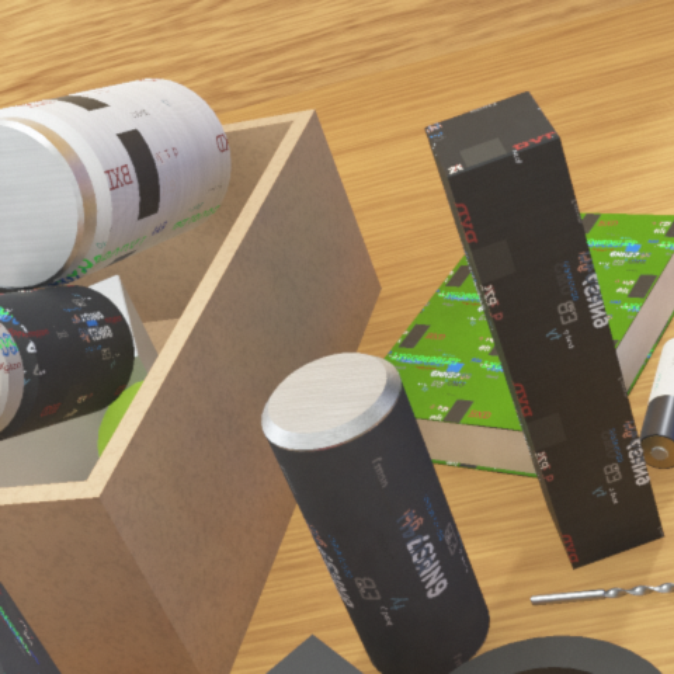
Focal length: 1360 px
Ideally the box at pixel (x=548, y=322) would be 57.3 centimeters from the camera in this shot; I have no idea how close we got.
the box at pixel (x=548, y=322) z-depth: 50.4 centimeters
